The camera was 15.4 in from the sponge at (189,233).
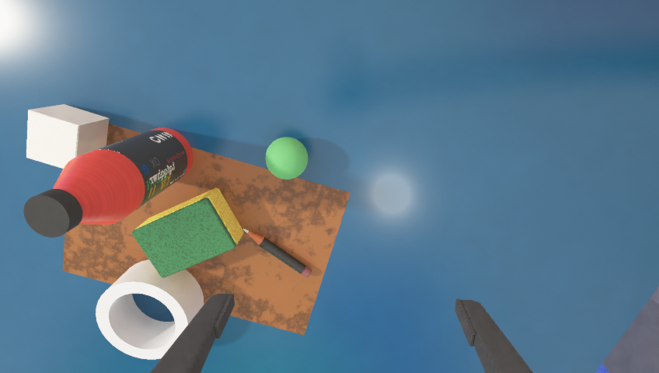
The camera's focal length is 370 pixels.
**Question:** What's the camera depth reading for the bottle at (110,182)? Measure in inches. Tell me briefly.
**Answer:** The camera is 10.9 in from the bottle at (110,182).

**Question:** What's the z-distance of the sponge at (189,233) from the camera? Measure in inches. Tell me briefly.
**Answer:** You said it's 15.4 in.

